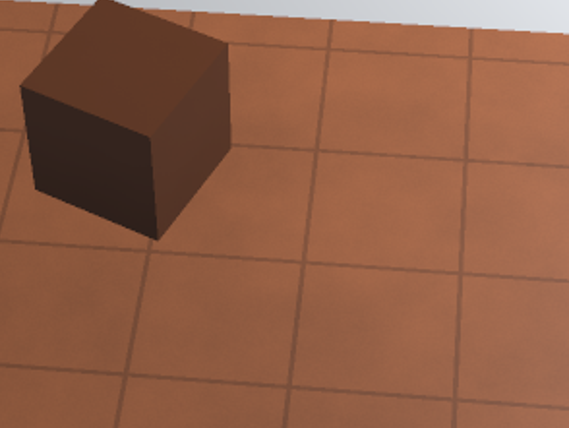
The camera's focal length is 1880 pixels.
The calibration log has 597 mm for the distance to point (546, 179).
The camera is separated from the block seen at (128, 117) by 551 mm.
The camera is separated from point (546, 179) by 597 mm.
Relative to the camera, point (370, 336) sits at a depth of 555 mm.
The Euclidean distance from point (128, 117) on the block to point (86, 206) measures 46 mm.
